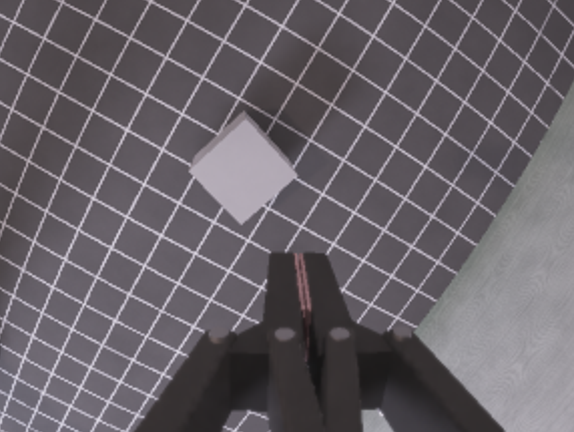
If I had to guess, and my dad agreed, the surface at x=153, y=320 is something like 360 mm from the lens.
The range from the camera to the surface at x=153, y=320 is 416 mm.
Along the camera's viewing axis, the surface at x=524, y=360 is 612 mm out.
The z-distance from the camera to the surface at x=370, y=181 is 395 mm.
